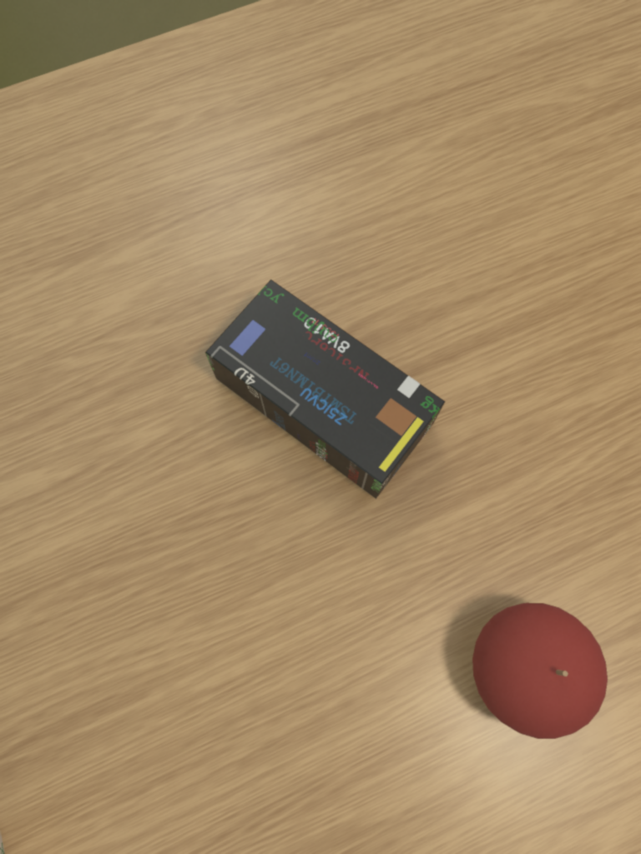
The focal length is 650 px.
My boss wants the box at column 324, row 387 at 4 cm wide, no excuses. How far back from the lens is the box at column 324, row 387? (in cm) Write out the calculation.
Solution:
True span ≈ 7.5 cm
Endpoints: (286, 431), (356, 339)
Span in pixels = √((356 − 286)² + (431 − 339)²) = 116 px
Distance = focal length × true span / span in pixels = 650 × 7.5 / 116 = 42.0 cm
